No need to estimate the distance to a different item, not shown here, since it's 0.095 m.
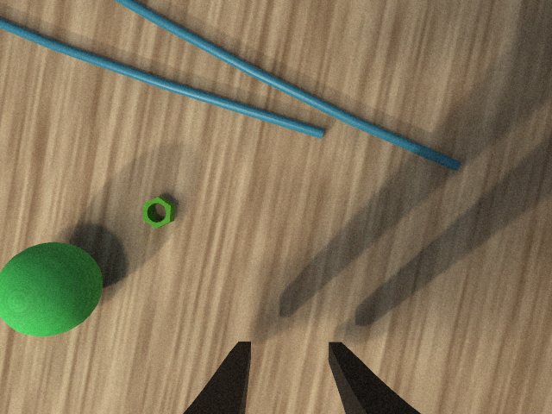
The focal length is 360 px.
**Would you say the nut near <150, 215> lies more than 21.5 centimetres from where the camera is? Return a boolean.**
False

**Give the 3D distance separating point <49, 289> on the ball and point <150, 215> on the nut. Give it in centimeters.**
Approximately 5 centimetres

